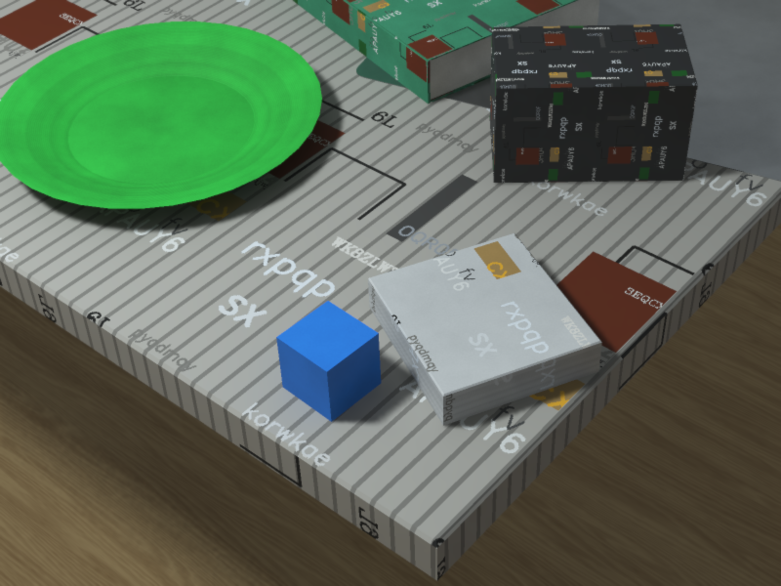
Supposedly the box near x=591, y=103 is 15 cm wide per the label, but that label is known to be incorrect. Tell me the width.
about 11.9 cm
